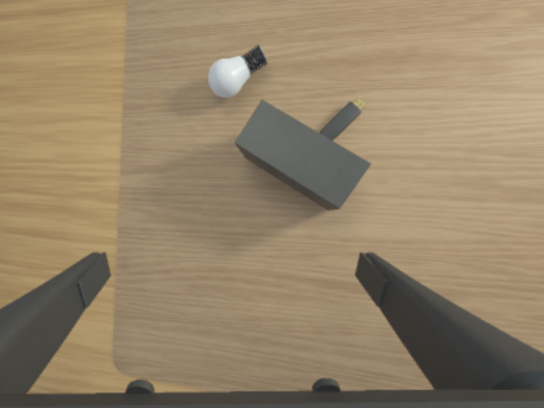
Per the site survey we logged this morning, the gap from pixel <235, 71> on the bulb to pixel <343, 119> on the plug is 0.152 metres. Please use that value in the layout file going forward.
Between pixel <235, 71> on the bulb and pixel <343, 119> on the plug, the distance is 0.152 metres.
